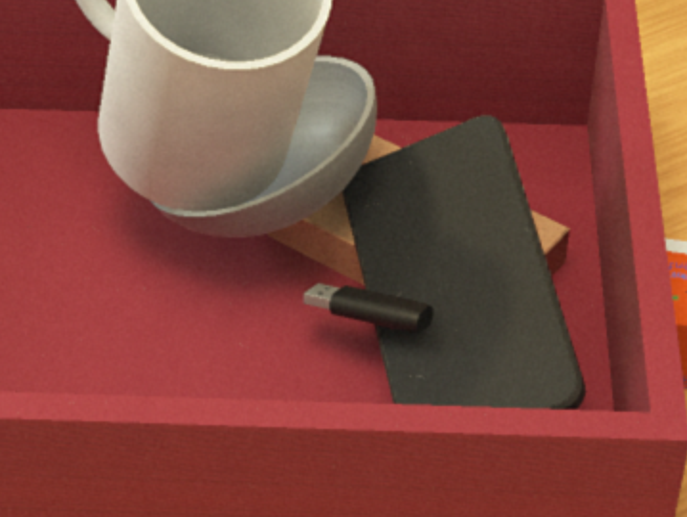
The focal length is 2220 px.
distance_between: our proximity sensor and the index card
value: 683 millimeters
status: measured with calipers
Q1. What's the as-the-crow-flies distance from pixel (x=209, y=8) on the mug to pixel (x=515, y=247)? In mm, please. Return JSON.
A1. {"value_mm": 154}

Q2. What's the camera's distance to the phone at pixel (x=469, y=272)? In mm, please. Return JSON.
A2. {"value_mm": 855}

